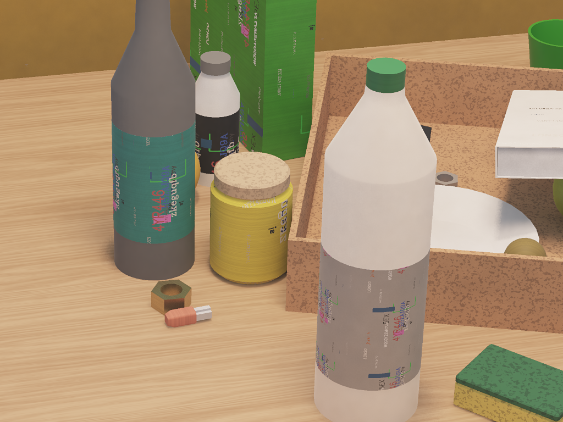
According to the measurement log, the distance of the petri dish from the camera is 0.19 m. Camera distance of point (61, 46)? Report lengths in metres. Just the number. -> 2.17
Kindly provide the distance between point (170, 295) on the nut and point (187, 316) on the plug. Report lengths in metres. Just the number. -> 0.03
